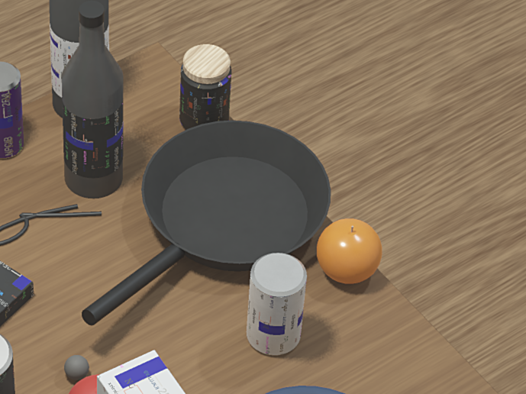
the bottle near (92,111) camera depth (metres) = 2.58
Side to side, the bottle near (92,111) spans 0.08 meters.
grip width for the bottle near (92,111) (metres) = 0.08
